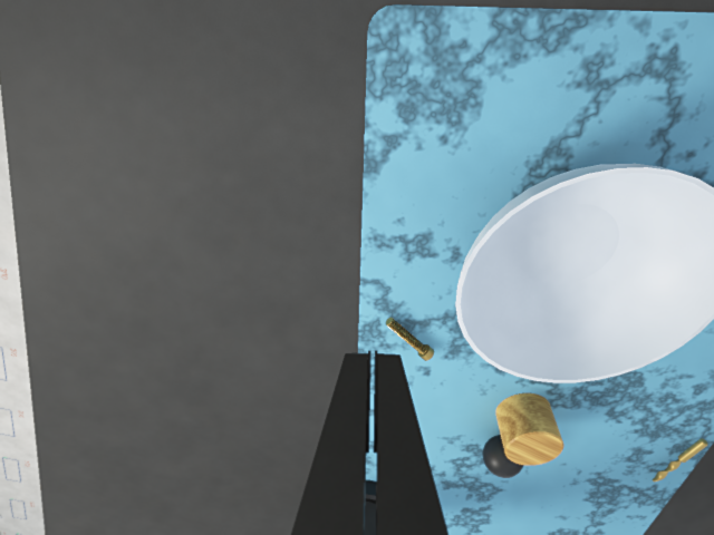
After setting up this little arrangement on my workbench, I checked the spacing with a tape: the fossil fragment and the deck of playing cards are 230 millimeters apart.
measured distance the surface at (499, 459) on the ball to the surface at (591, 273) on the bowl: 207 millimeters
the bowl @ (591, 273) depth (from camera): 369 millimeters
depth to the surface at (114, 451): 533 millimeters
